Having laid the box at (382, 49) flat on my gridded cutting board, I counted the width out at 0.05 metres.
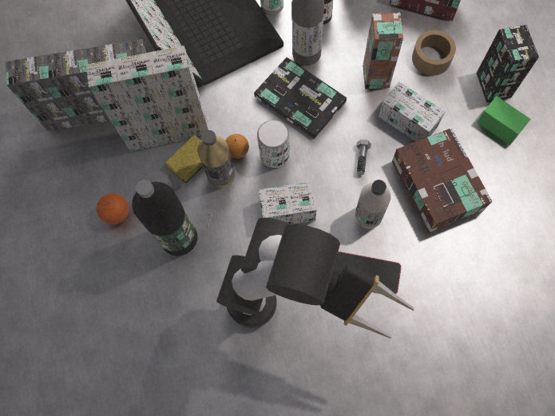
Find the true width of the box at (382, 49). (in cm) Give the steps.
Real size ≈ 5.0 cm, as given
No estimate is needed, so the answer is 5.0 cm.
